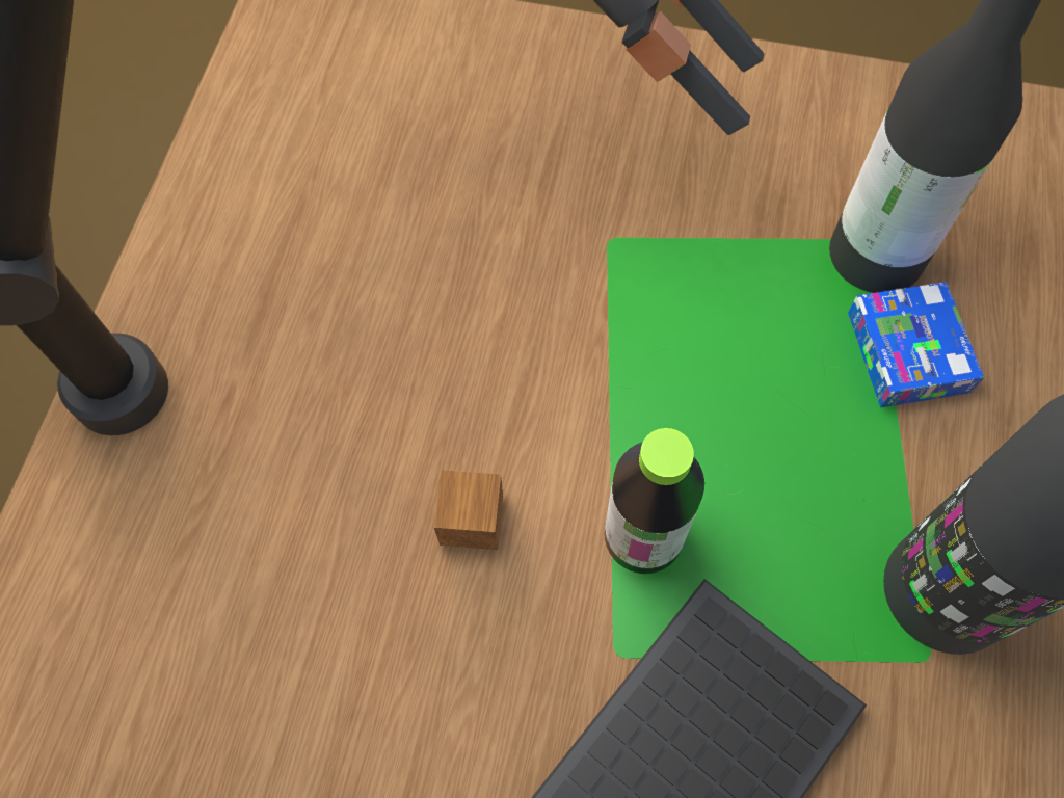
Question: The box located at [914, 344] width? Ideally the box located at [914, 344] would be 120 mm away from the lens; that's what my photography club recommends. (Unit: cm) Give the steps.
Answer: Distance ≈ 77.2 cm
Edges: (865, 361), (963, 327)
Size in pixels = √((963 - 865)² + (361 - 327)²) = 104 px
Focal length ≈ 1040 px
Physical size = distance · size in pixels / focal length = 77.2 · 104 / 1040 = 7.7 cm
